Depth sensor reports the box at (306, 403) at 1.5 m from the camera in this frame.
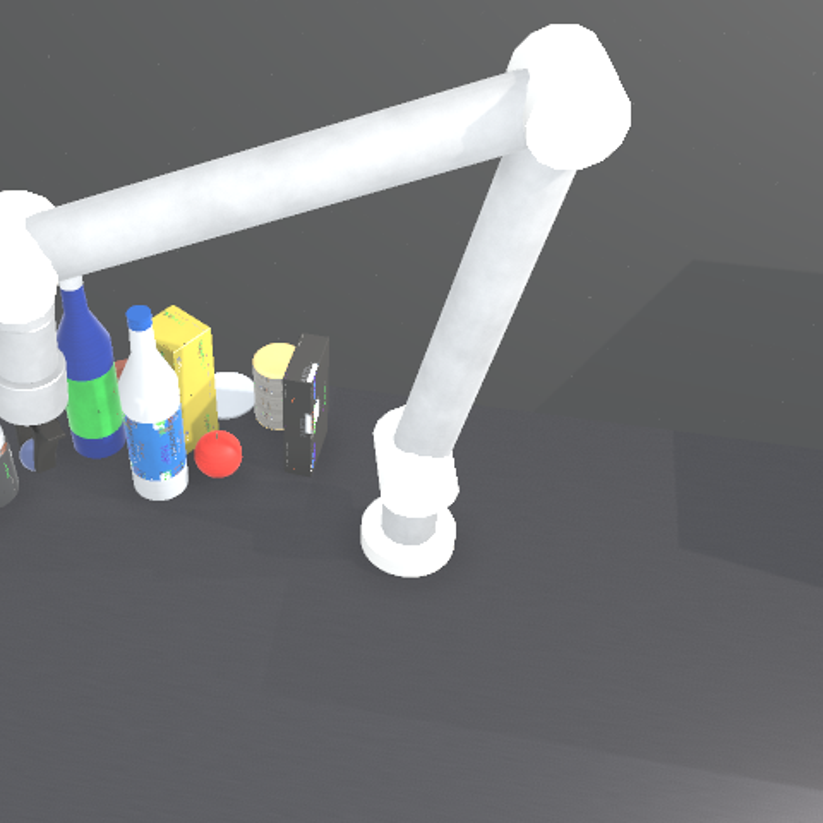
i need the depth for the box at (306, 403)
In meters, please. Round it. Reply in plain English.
The box at (306, 403) sits 1.5 m from the camera.
